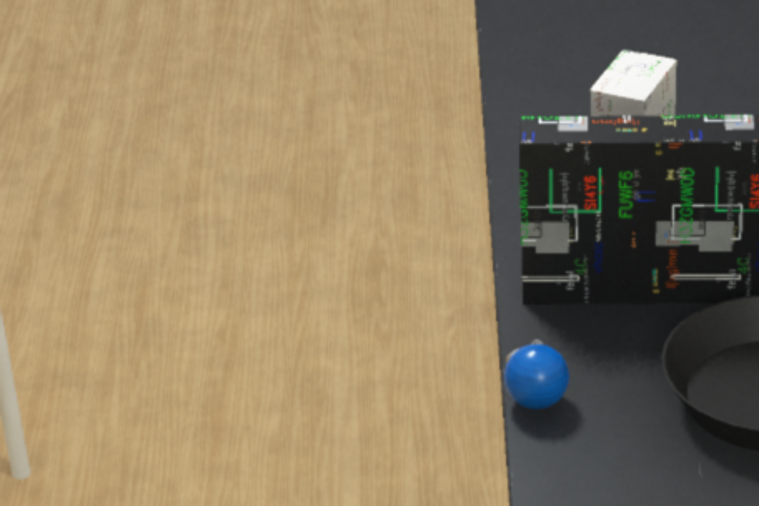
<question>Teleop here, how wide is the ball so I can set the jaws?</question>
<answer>~6 cm</answer>
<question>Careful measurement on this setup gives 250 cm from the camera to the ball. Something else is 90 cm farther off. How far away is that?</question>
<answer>340 cm</answer>
